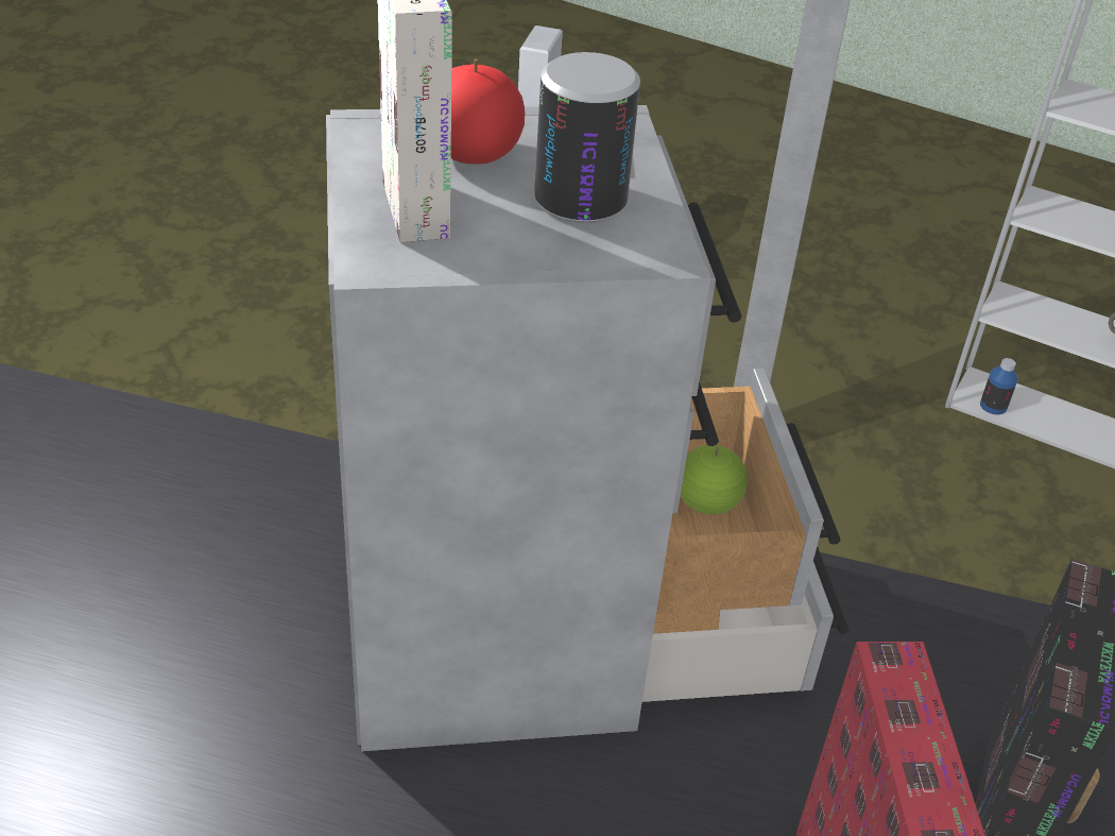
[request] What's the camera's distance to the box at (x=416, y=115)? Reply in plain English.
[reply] The camera is separated from the box at (x=416, y=115) by 960 millimeters.
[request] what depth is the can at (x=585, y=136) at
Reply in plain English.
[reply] The distance between the lens and the can at (x=585, y=136) is 1006 millimeters.
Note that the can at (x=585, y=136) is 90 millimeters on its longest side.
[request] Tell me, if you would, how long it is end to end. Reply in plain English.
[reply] The span of the can at (x=585, y=136) along its longest direction is 90 millimeters.
